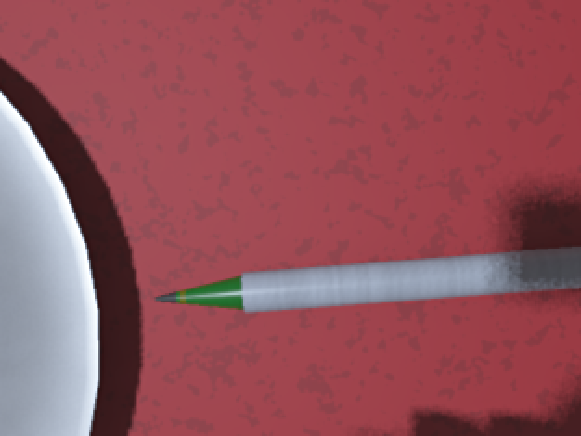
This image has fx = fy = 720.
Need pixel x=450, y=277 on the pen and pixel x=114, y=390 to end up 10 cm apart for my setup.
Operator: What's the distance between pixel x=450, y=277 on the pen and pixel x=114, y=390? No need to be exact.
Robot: 9 cm
